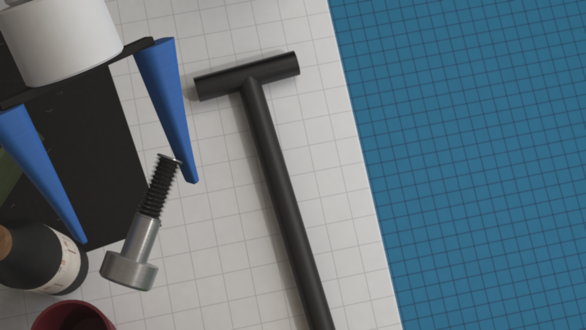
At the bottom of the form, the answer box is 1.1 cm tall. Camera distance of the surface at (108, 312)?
It's about 82.9 cm away.
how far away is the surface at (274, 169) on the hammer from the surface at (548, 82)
Roughly 114 cm.
